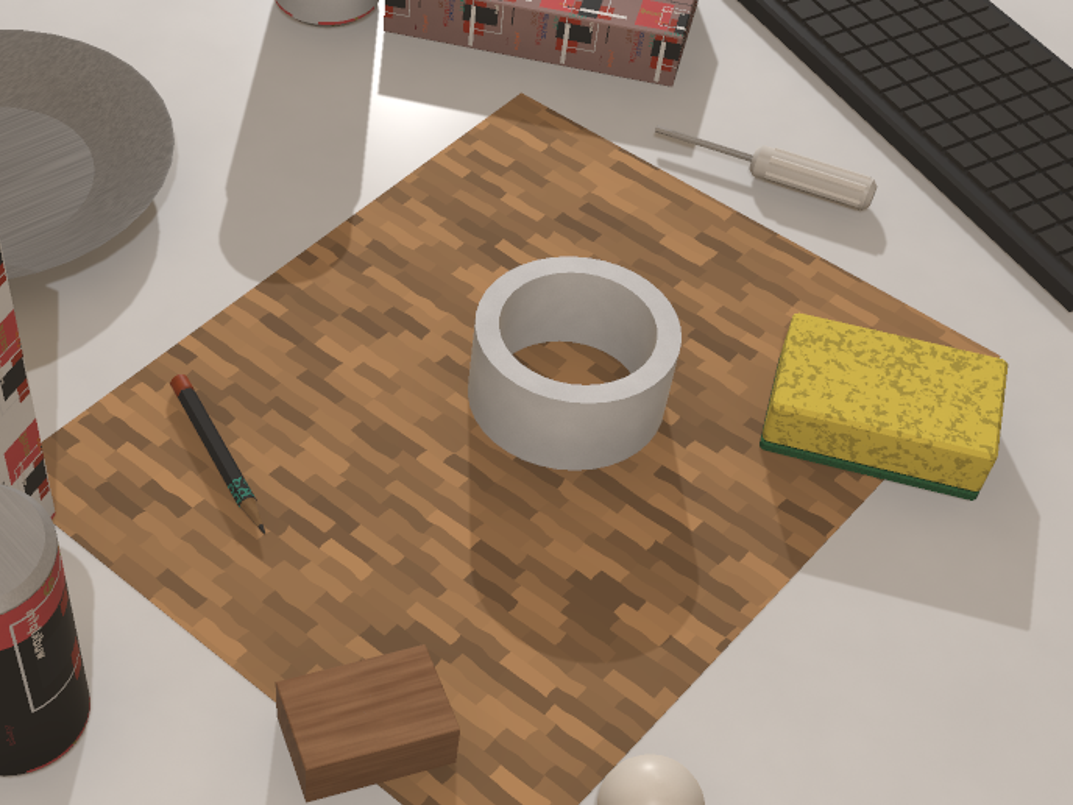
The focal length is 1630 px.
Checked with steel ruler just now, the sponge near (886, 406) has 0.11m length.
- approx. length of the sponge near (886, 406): 0.11m
